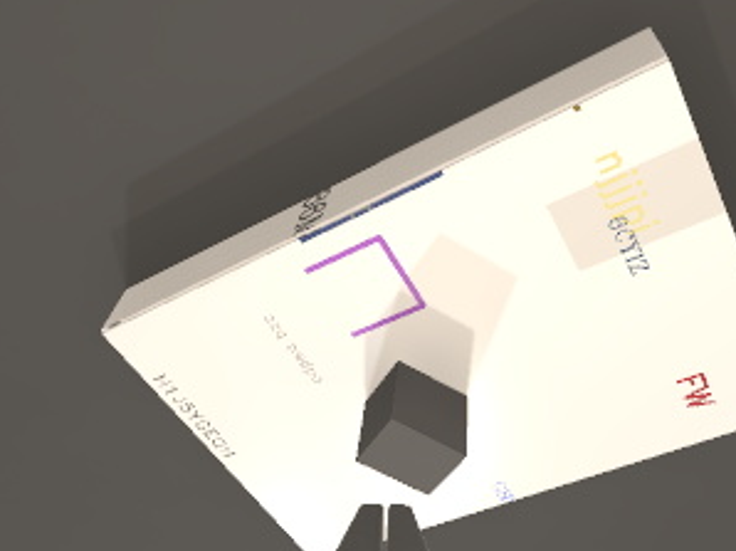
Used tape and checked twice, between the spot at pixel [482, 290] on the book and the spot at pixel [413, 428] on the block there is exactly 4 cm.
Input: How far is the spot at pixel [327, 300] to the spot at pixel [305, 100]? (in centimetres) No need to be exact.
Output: about 5 cm
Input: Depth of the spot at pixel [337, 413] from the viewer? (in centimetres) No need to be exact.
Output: about 24 cm
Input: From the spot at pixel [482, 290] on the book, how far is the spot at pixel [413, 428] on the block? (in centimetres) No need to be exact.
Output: 4 cm
